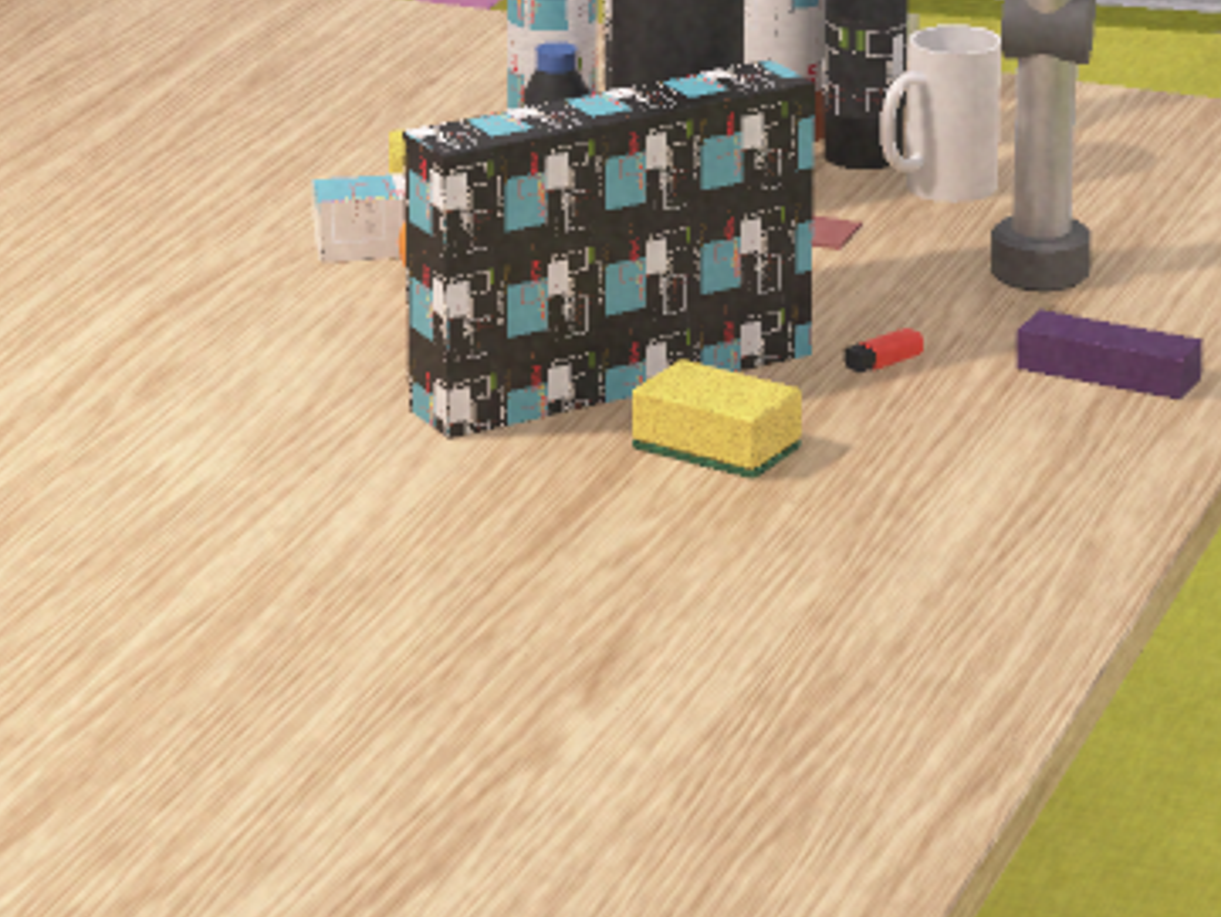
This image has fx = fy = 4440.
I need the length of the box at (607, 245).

0.9 ft.

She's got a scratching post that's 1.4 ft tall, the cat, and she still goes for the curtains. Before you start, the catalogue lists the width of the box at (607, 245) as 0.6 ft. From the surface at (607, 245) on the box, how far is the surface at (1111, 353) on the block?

1 ft.

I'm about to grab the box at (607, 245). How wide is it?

0.6 ft.

